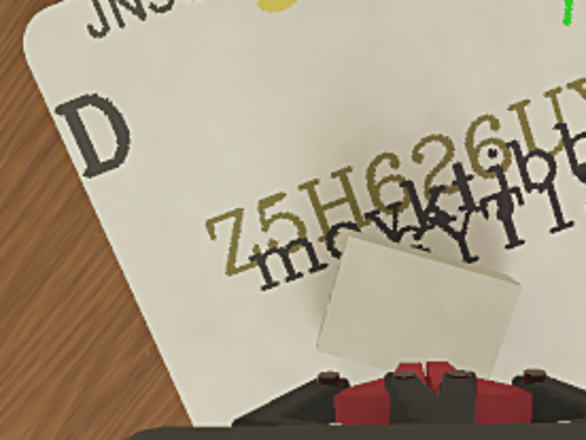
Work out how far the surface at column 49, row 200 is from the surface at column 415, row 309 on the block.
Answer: Approximately 5.3 inches
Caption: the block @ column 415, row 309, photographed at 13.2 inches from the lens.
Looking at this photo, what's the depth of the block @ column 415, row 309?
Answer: 13.2 inches
